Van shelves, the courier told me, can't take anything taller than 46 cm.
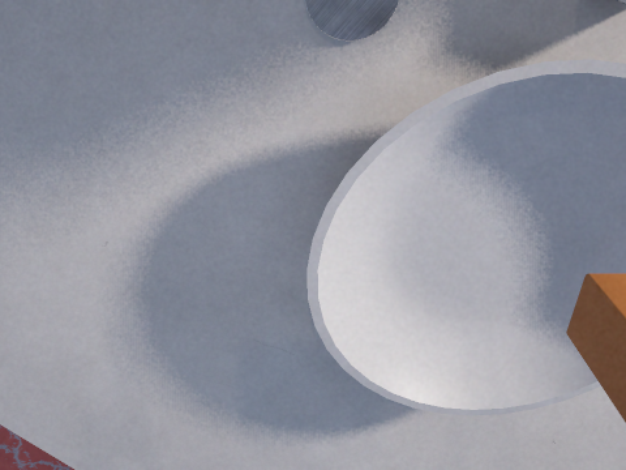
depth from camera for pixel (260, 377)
20.6 cm.
